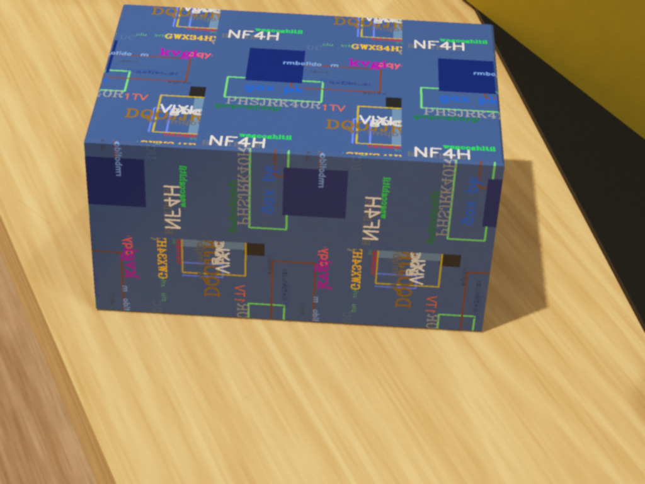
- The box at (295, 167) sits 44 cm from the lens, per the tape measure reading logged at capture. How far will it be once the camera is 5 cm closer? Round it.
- 39 cm
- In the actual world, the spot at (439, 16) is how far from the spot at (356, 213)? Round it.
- 20 cm
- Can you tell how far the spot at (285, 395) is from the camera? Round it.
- 45 cm
